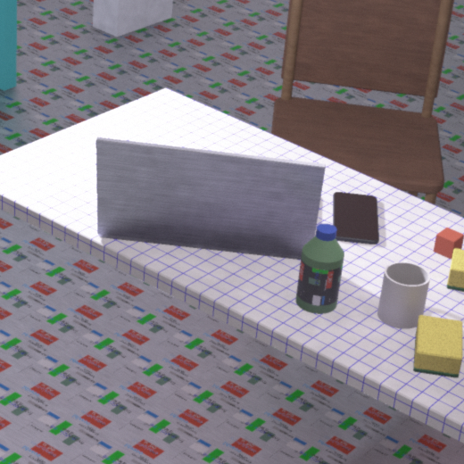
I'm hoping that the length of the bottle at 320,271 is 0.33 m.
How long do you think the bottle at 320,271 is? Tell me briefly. Along its longest axis, the bottle at 320,271 measures 0.14 m.
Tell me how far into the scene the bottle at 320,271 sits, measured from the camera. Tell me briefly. Relative to the camera, the bottle at 320,271 sits at a depth of 2.11 m.
